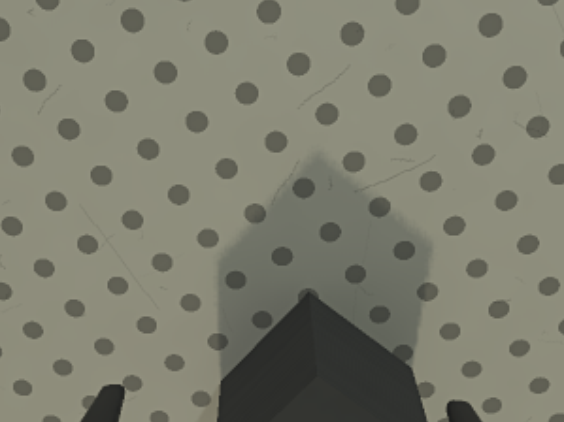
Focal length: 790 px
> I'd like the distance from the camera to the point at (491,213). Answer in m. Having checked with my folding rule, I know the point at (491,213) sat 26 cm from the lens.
0.26m
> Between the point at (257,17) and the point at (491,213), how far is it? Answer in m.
0.098m
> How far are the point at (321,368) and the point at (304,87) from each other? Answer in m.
0.084m
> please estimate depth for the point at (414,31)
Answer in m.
0.236m
